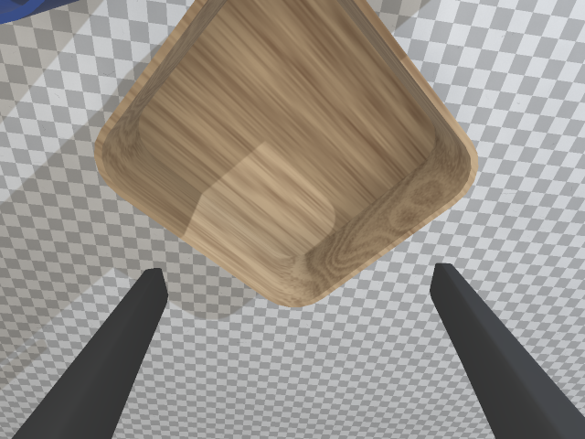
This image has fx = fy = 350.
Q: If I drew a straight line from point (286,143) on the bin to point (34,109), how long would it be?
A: 16.8 centimetres.
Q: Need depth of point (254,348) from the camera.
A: 35.8 centimetres.
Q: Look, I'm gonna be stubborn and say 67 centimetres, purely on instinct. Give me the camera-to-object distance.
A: 35.8 centimetres.
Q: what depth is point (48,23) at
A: 20.6 centimetres.
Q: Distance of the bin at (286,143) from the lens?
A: 24.2 centimetres.
